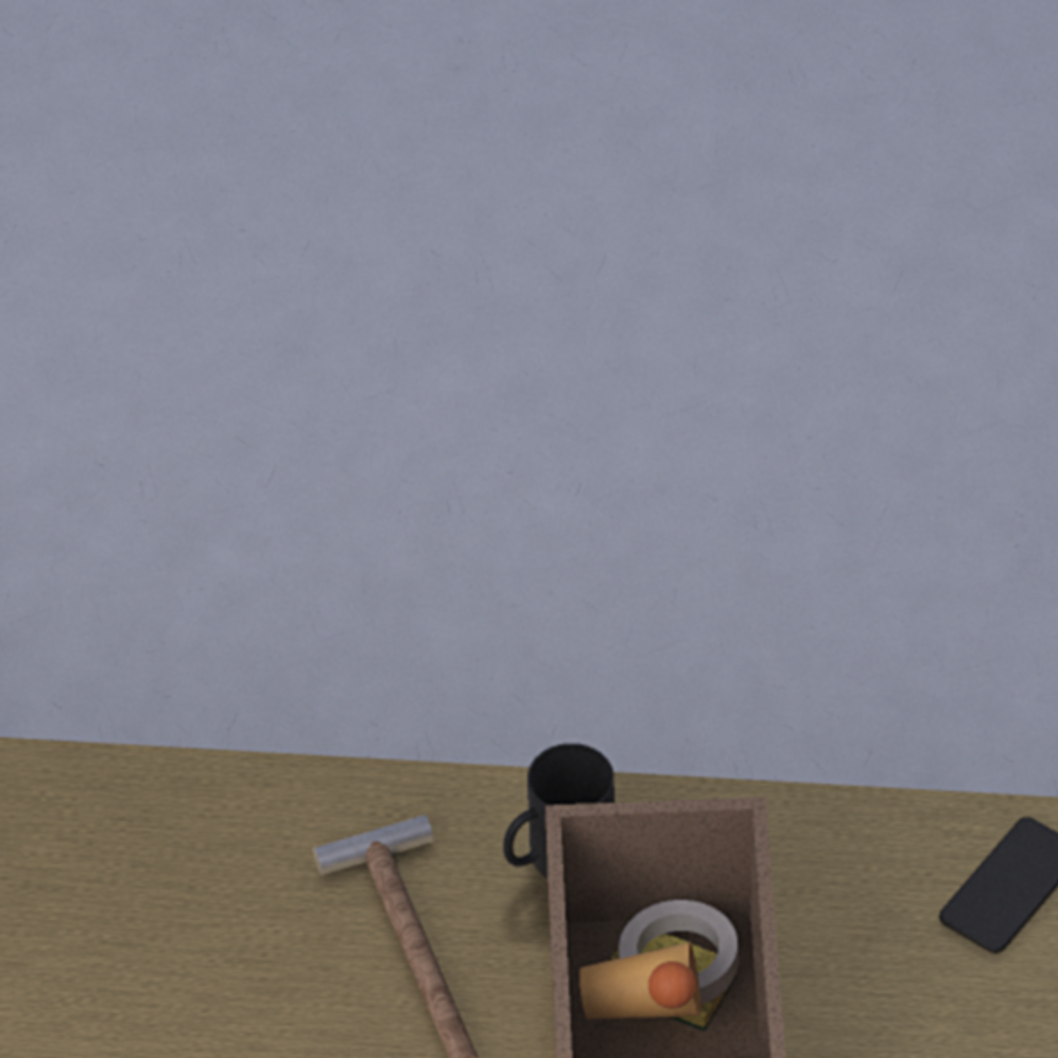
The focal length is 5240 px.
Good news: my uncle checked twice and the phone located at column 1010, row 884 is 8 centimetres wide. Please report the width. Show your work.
Real size ≈ 8.0 cm (from the question)
So the width is 8.0 cm.
